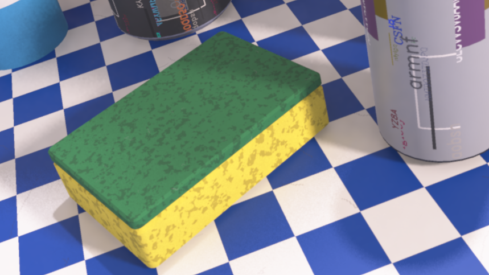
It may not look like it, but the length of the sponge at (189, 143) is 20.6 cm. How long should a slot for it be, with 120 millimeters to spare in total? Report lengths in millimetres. 326 millimeters.
